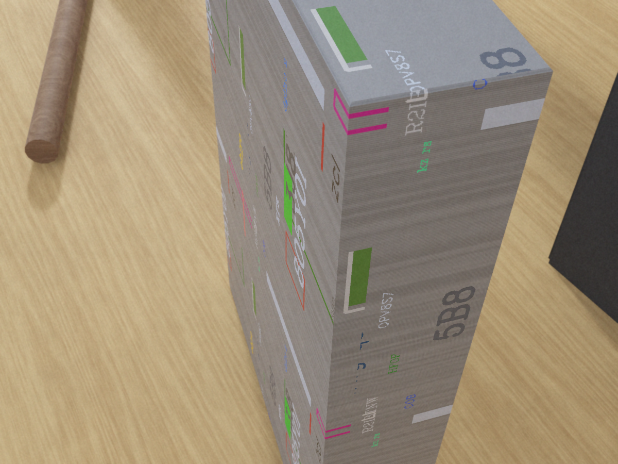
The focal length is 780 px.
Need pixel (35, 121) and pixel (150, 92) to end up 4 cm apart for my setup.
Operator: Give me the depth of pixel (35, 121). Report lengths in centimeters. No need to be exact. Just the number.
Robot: 61
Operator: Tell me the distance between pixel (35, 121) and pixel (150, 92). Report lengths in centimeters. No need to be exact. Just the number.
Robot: 11
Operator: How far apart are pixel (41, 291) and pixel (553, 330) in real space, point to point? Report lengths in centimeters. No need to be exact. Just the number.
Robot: 34
